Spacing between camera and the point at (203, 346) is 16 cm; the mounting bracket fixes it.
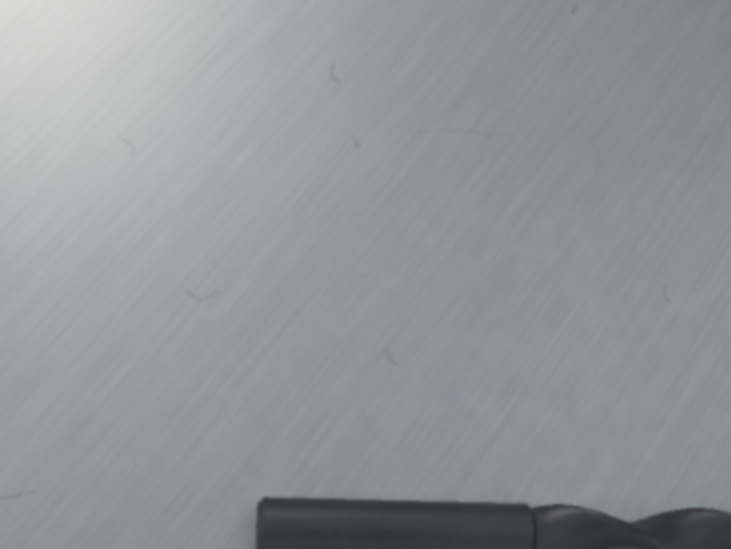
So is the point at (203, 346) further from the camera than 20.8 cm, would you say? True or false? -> False.
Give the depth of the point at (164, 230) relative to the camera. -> Roughly 16.6 cm.
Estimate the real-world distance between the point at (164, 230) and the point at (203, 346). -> Roughly 1.9 cm.
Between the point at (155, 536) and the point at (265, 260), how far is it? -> Roughly 4.2 cm.
